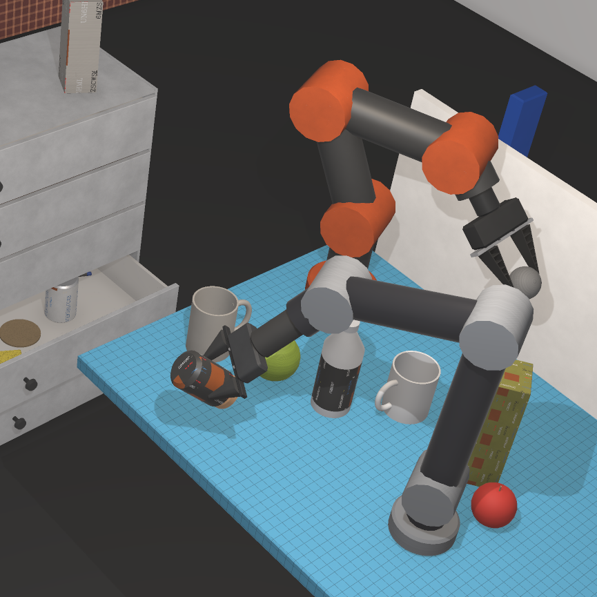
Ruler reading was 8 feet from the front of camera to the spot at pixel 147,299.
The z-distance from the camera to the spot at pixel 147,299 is 8 feet.
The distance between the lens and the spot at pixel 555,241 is 6.2 feet.
